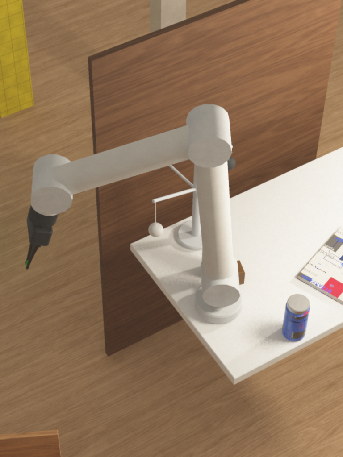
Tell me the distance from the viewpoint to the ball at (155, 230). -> 291cm
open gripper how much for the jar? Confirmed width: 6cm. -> 6cm
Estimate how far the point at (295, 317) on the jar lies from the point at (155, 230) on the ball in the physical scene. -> 44cm
